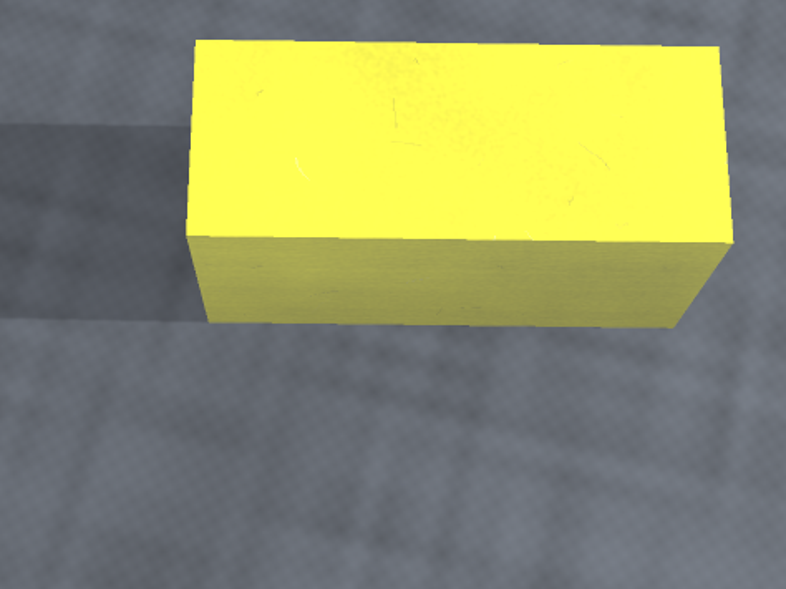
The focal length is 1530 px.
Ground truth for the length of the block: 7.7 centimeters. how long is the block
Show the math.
Physical span: about 7.7 cm (your figure)
There's nothing to calculate: the length is 7.7 cm.
